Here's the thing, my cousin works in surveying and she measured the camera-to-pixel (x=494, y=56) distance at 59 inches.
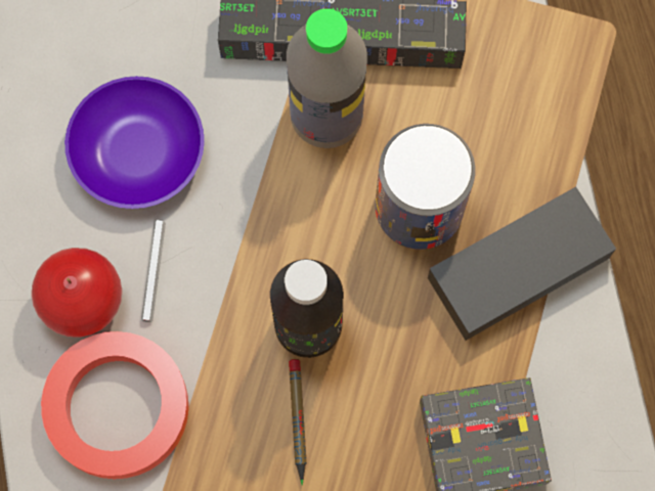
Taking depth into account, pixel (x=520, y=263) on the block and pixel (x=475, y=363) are 4 inches apart.
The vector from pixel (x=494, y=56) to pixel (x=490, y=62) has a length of 0.3 inches.
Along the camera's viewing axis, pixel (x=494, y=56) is 59 inches out.
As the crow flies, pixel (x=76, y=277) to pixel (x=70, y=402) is 4.8 inches.
